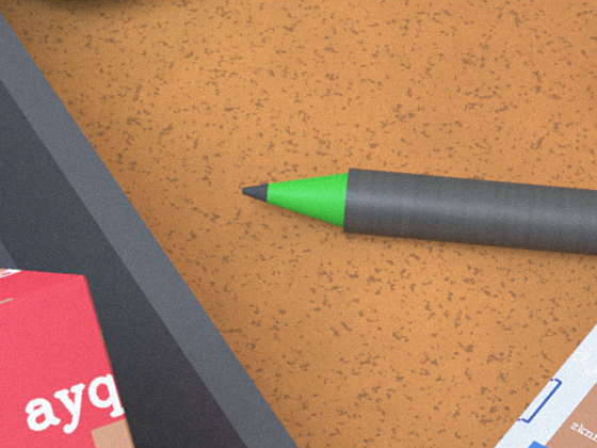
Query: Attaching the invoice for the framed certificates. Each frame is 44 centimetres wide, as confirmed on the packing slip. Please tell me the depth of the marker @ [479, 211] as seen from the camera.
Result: 89.9 centimetres
